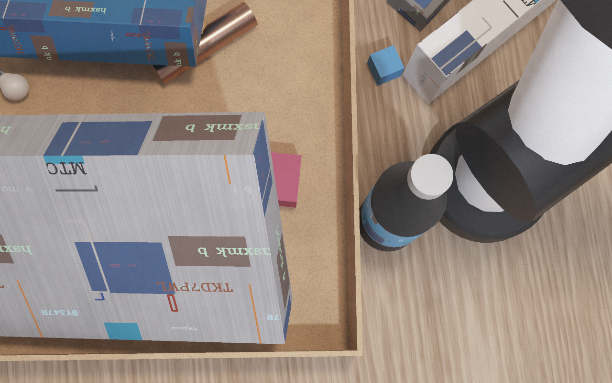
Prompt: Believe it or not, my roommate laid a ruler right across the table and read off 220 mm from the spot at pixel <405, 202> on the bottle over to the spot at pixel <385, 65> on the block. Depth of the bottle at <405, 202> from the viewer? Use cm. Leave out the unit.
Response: 63

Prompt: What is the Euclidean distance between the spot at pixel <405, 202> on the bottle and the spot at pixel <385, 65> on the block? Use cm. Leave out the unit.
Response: 22

